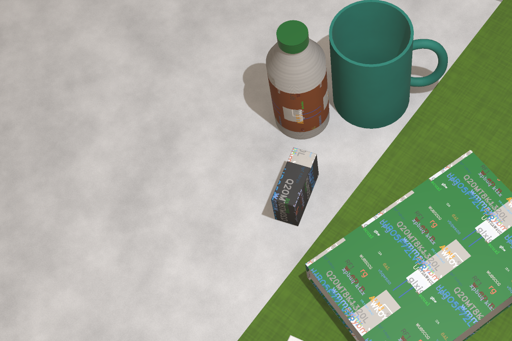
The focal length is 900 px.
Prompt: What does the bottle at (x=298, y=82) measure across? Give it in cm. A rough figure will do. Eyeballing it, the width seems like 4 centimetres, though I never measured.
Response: Approximately 6 centimetres.

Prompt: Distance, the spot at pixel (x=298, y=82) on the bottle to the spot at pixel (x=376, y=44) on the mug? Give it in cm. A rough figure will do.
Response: Close to 13 centimetres.

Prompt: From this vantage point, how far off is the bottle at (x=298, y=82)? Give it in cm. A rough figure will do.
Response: Around 86 centimetres.

